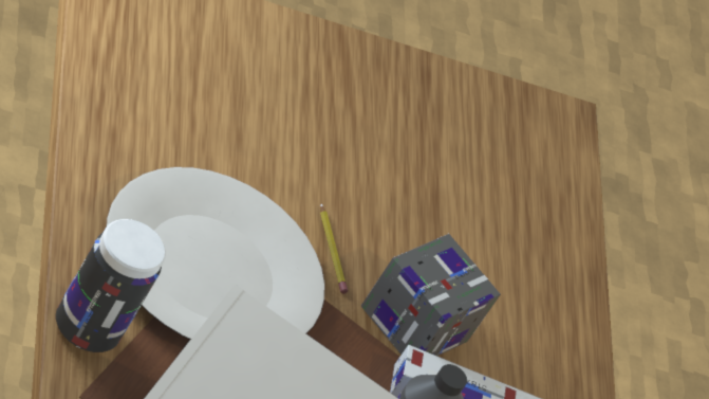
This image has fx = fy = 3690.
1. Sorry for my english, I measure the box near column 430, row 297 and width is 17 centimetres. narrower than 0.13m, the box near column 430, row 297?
No.
